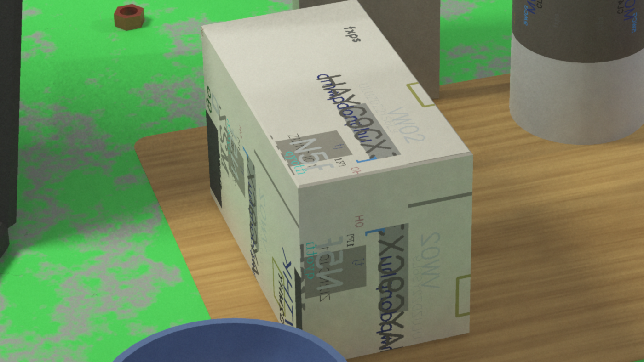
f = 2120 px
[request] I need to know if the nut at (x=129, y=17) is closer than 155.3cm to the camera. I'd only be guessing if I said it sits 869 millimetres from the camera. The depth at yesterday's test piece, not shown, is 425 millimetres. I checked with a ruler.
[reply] Yes
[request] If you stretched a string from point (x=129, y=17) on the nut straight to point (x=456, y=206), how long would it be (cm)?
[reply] 28.8cm
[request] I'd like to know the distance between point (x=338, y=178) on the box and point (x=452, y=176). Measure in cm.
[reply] 4.3cm
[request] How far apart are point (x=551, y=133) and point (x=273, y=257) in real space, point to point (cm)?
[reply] 17.2cm
